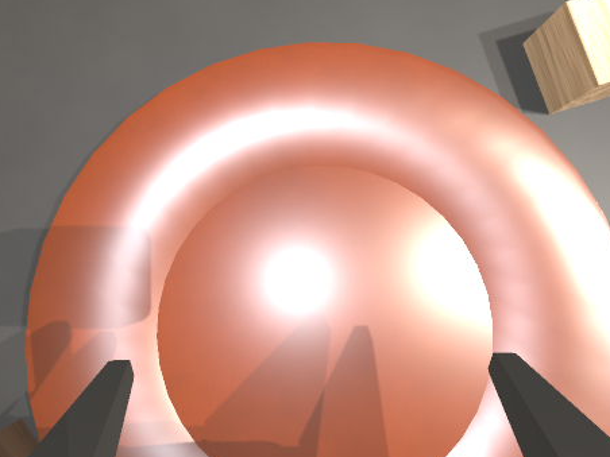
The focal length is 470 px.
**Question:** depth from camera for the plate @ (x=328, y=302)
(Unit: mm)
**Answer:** 213 millimeters.

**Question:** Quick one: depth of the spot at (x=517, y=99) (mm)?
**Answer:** 228 millimeters.

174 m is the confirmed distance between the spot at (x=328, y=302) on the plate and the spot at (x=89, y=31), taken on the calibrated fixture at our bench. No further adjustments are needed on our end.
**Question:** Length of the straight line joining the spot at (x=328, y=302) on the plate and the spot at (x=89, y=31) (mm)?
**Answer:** I think there's been a mix-up: it looks like 174 millimeters, not 174 m.

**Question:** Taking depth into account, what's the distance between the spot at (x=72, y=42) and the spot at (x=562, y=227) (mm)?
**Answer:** 241 millimeters.

